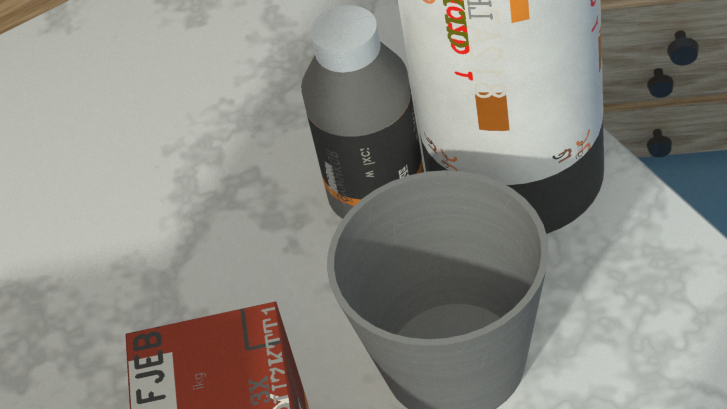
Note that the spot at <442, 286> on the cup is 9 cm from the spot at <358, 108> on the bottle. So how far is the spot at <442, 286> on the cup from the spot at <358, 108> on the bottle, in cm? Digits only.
9

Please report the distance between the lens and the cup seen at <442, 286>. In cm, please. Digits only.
66.1

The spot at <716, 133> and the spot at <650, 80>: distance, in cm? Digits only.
13.8

